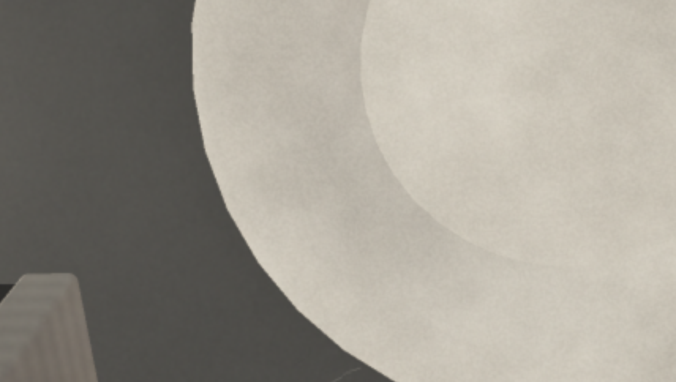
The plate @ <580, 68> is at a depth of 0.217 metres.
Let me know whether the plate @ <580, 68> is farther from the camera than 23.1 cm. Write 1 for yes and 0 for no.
0
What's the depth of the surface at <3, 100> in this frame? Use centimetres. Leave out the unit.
25.1
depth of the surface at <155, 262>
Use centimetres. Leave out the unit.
25.7
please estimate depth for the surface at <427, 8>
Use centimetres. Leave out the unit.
22
